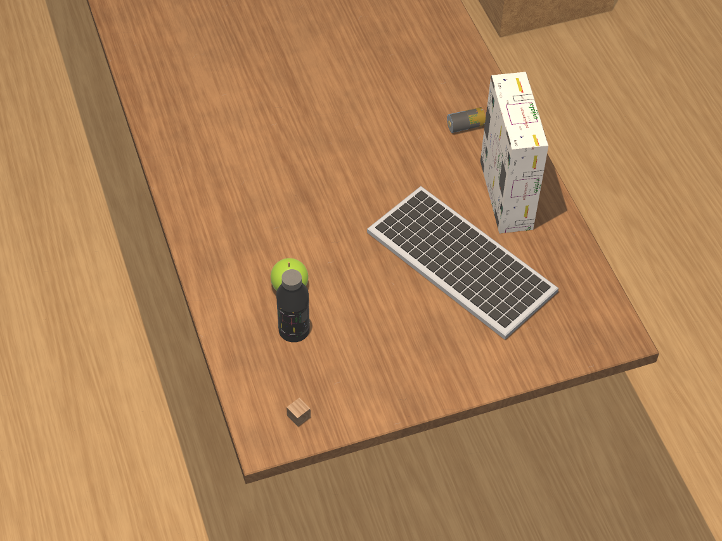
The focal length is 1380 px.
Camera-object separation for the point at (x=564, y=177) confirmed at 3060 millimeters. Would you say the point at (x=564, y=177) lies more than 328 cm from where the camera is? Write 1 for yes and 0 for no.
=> 0
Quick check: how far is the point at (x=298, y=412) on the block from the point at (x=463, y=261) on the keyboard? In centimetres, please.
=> About 35 cm
